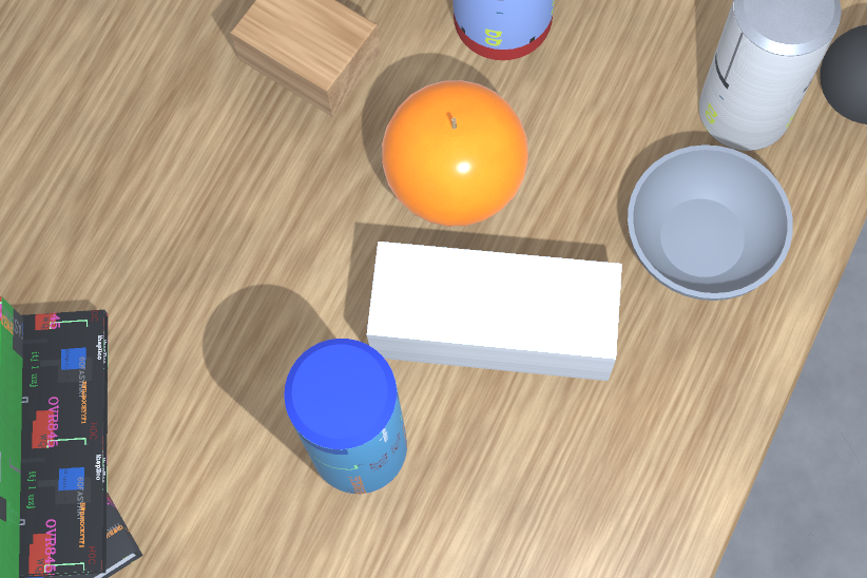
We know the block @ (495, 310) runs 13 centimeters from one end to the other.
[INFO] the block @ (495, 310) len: 13 centimeters.
